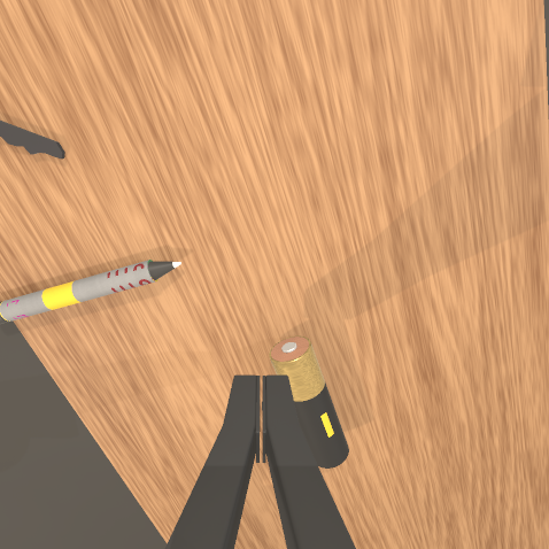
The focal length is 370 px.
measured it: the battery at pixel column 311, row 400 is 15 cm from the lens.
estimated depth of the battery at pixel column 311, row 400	15 cm.
